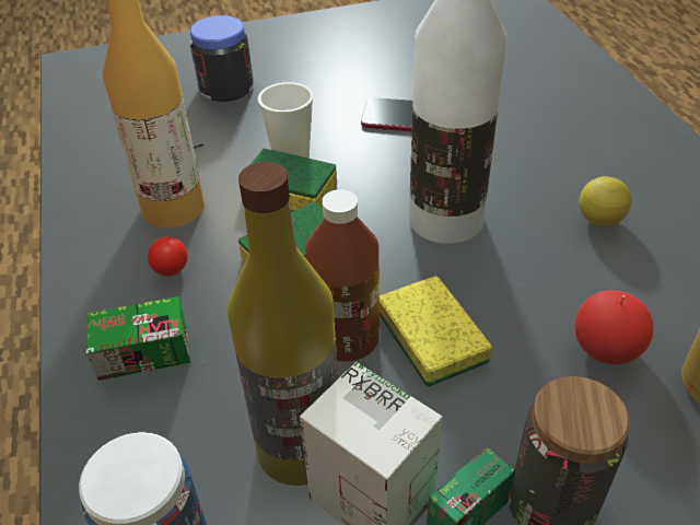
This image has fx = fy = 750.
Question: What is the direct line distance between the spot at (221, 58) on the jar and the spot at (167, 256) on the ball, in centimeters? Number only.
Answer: 36

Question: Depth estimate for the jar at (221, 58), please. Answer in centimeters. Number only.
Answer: 103

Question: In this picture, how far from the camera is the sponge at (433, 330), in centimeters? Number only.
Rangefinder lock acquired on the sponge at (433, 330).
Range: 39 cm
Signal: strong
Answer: 39

